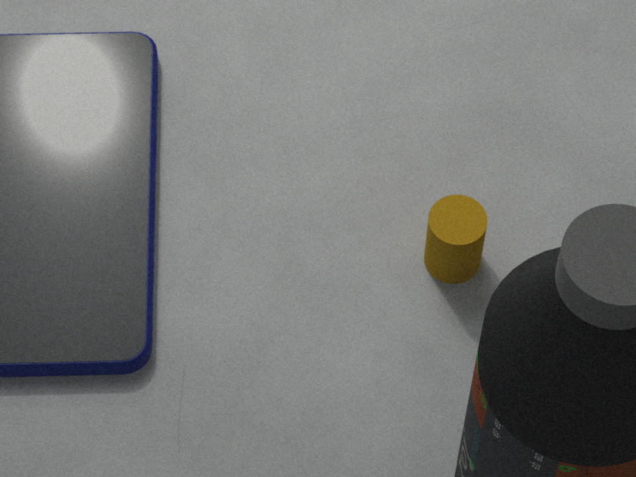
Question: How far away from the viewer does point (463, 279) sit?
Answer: Around 24.3 in.

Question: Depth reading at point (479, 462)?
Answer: That's 20.6 in.

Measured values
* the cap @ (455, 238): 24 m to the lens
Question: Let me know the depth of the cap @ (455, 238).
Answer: It looks closer to 23.5 in, so I'd double-check that 24 m.

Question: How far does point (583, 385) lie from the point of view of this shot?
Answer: 18.2 in, roughly.

